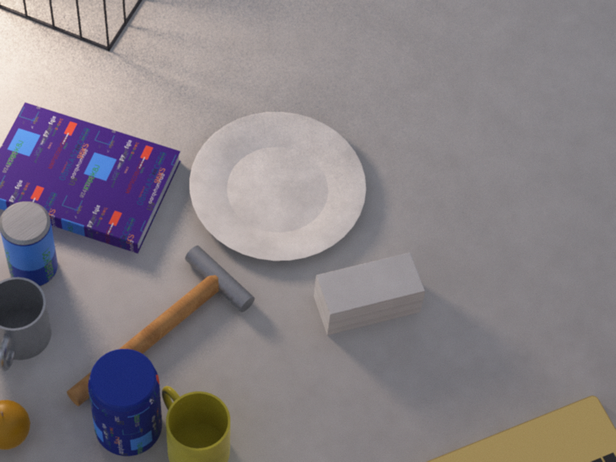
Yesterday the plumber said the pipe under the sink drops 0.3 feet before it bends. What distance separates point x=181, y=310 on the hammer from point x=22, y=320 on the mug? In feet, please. 0.7 feet
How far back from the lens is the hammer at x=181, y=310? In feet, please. 6.9 feet
